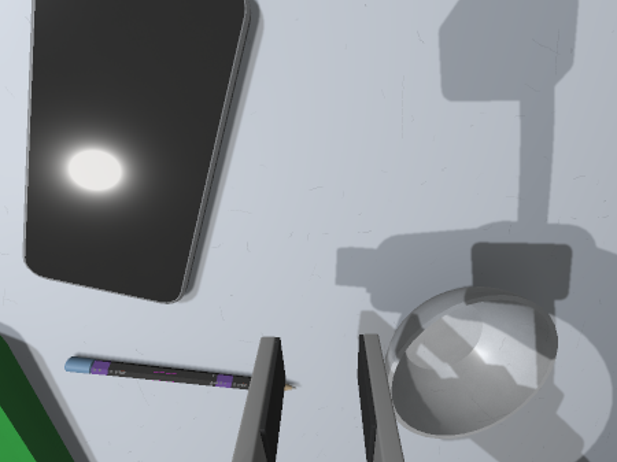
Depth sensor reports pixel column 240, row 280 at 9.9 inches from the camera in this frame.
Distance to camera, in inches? 9.9
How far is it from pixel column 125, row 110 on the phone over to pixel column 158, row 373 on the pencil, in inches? 7.8
